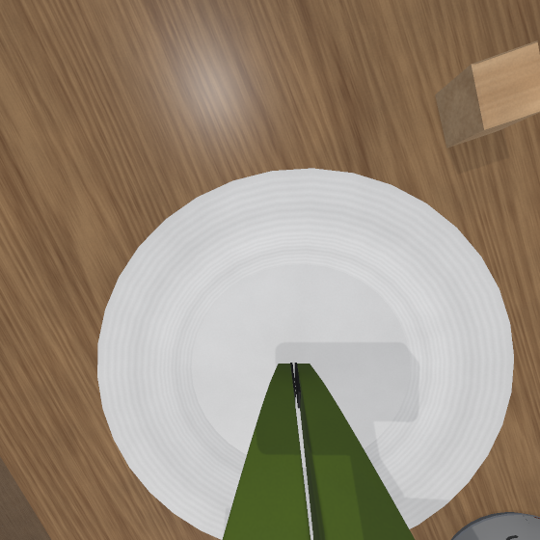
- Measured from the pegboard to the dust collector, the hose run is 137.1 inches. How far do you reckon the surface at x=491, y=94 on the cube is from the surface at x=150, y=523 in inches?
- About 11.4 inches.
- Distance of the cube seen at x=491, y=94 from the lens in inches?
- About 4.2 inches.
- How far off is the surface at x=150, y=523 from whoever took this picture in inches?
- About 6.7 inches.
